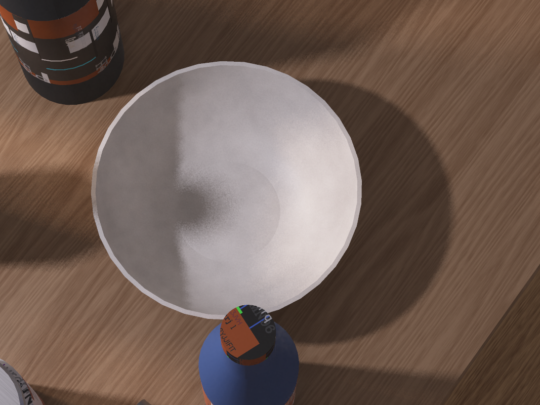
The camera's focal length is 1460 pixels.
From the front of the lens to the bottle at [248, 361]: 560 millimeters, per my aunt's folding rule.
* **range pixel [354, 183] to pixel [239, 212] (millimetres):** 67
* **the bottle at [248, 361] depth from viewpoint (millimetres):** 560
